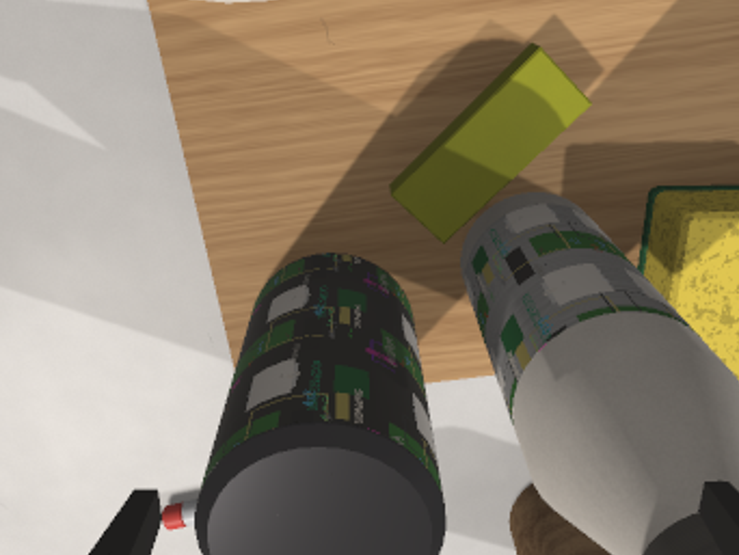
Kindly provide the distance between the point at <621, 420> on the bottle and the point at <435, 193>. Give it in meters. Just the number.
0.125
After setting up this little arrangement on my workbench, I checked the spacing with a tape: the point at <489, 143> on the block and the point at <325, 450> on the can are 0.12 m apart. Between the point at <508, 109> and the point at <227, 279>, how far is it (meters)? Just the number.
0.117
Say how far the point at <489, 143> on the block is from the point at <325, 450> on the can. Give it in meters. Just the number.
0.12
